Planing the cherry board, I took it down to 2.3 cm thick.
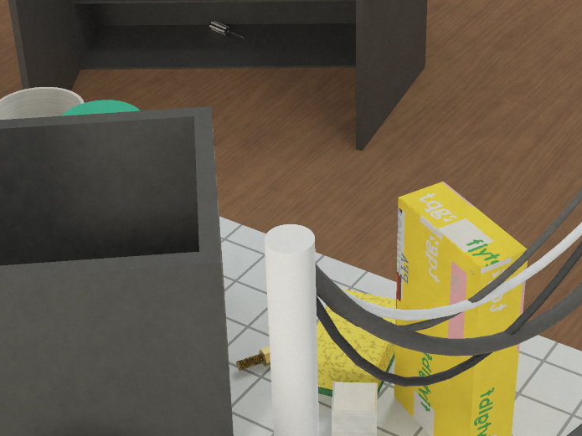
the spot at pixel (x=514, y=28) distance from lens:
306.5 cm
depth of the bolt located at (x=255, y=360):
100.8 cm
